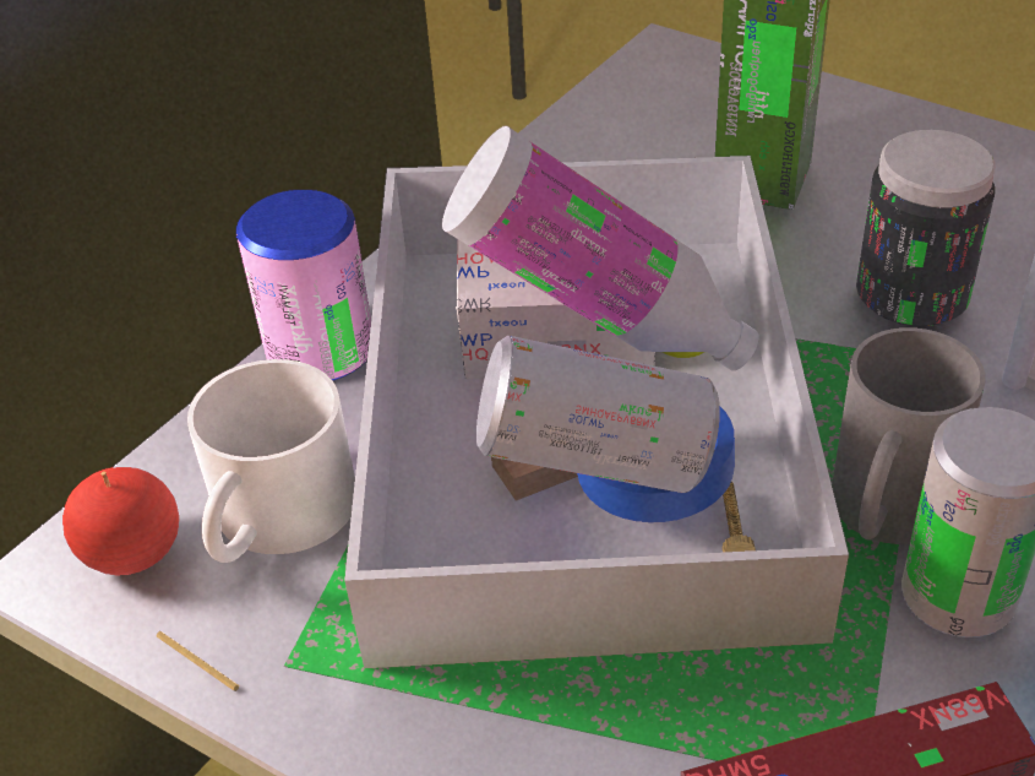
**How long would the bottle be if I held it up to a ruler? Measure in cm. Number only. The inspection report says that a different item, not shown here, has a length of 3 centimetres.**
21

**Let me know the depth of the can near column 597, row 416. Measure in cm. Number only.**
71

